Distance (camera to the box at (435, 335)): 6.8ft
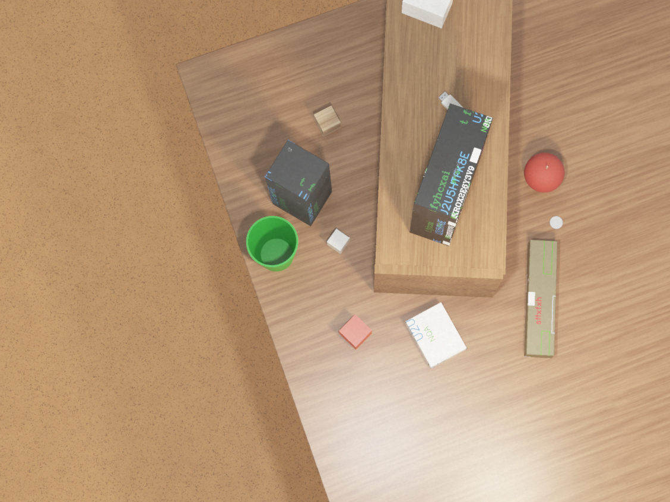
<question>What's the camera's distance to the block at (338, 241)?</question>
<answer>6.9ft.</answer>
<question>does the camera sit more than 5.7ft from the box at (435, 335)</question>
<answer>Yes.</answer>
